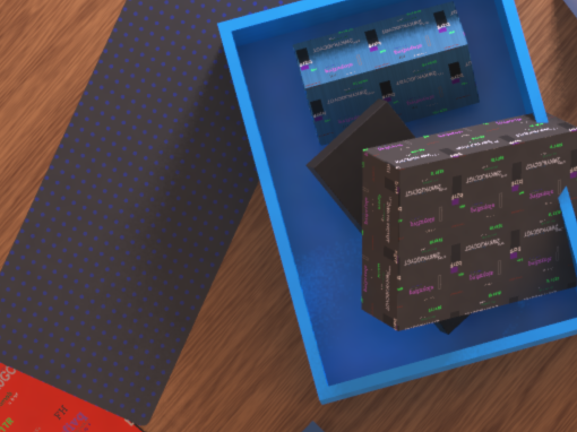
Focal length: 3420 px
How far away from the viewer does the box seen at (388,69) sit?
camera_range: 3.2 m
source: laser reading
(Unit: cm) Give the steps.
Depth = 320.0 cm (from the question)
Answer: 320.0 cm
